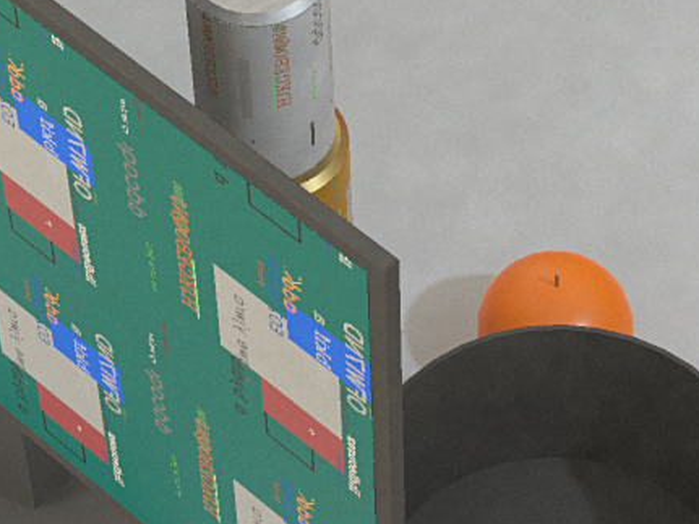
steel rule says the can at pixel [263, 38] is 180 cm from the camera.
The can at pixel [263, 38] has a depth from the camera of 180 cm.
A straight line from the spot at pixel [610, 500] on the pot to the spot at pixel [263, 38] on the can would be 43 cm long.
